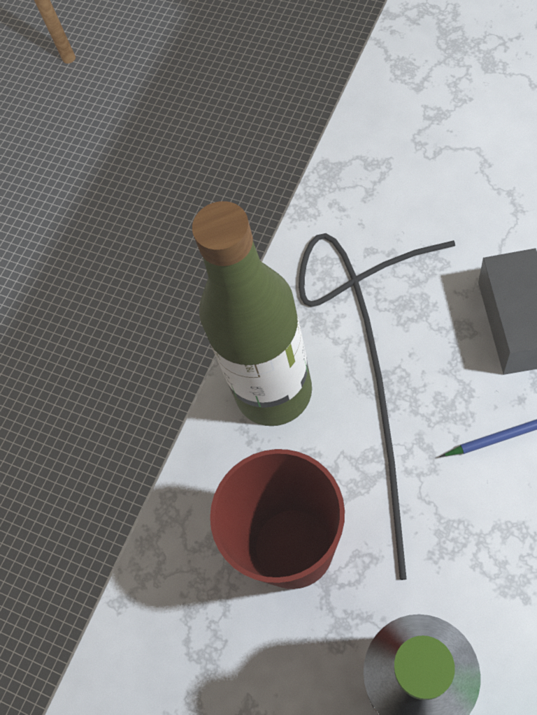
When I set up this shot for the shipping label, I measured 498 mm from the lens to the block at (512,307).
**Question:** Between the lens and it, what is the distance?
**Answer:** 498 mm

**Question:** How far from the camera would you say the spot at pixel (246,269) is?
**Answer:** 381 mm

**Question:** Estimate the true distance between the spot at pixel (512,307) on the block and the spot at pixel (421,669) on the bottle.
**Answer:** 229 mm

